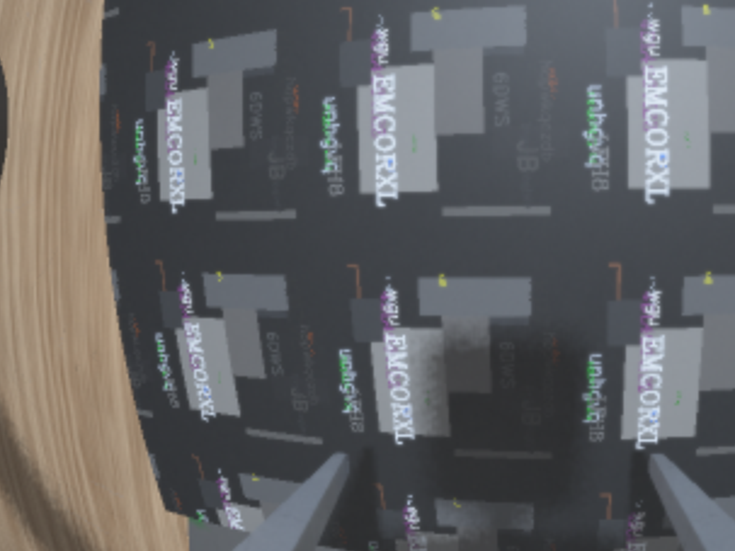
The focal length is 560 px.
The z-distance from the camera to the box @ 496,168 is 12 cm.
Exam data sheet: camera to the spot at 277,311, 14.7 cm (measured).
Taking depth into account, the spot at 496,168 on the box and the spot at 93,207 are 16.4 cm apart.
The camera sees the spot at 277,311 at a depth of 14.7 cm.
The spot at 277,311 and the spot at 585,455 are 8.7 cm apart.
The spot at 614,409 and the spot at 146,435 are 14.6 cm apart.
